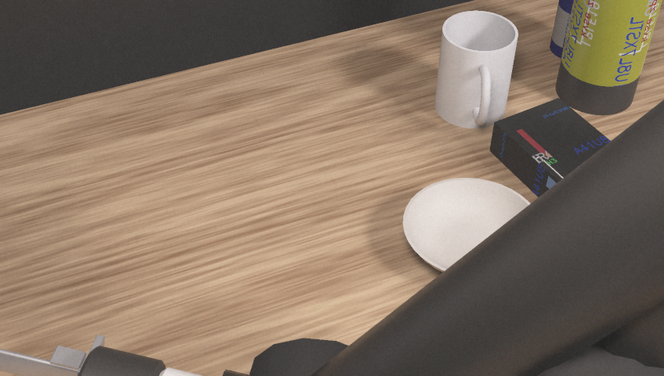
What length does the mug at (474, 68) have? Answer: 0.127 metres
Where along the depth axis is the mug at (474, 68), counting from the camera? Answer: 0.935 metres
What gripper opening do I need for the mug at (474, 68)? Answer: 0.077 metres
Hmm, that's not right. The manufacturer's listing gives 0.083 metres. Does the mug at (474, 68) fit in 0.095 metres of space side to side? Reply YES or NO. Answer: YES
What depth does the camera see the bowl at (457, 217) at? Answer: 0.952 metres
